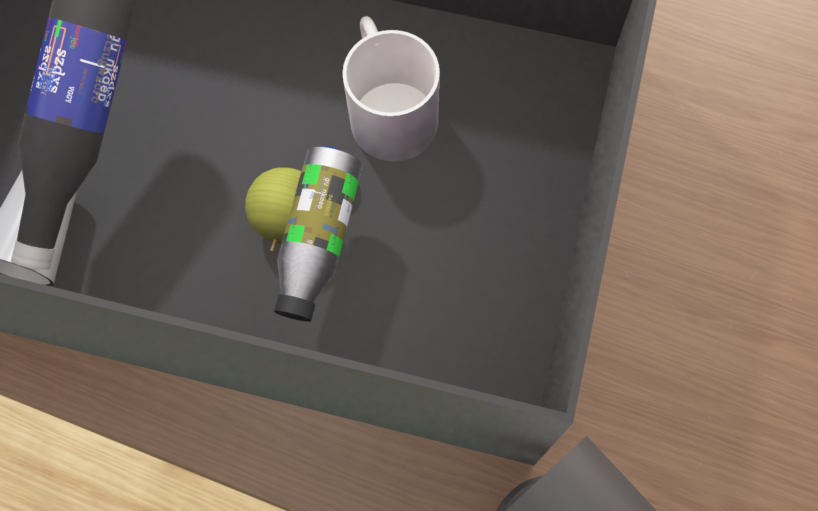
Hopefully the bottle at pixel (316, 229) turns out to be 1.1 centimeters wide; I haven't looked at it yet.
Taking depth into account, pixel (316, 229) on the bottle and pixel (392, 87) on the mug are 20.4 centimeters apart.
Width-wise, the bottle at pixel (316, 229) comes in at 4.5 centimeters.
